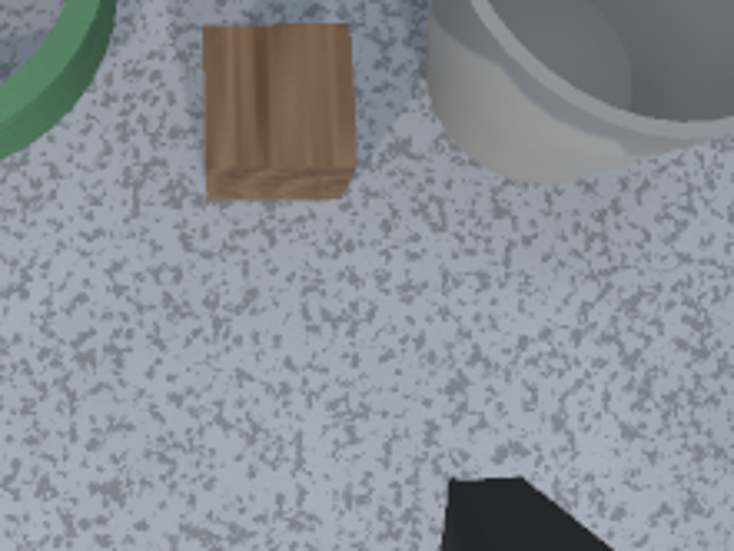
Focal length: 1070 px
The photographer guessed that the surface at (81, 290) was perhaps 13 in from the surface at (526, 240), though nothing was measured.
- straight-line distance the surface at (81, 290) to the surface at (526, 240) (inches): 4
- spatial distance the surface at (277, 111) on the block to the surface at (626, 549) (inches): 5
